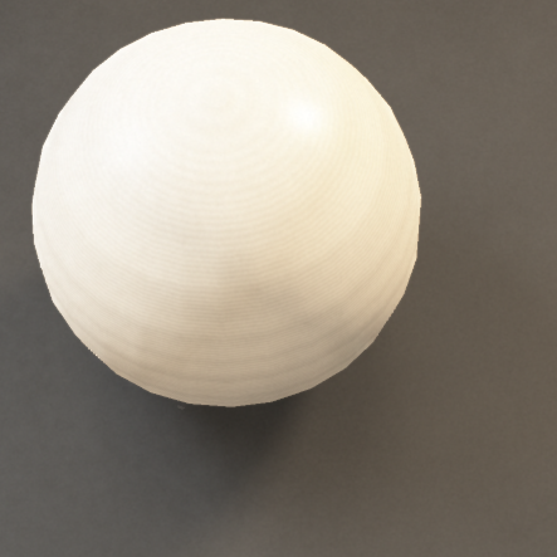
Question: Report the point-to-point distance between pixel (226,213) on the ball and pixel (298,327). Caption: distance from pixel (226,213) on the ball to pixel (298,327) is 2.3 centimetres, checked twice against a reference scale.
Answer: 2.3 centimetres

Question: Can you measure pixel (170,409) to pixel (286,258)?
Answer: Approx. 6 centimetres

